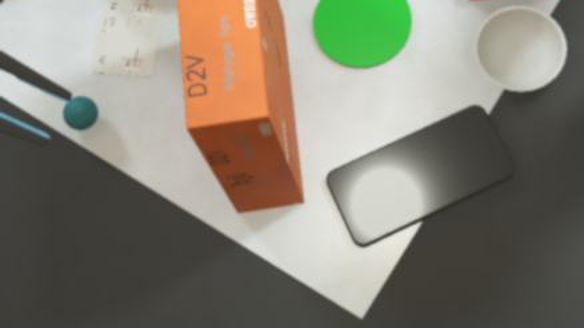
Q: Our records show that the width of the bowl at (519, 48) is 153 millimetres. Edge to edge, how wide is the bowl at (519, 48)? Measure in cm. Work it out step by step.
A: Real size = 15.3 cm, as given
So the width is 15.3 cm.
